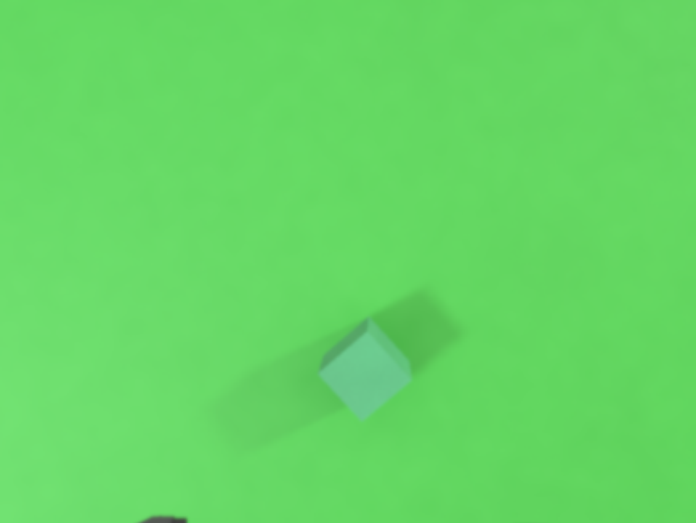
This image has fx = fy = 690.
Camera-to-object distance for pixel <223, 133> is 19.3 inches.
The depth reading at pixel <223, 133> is 19.3 inches.
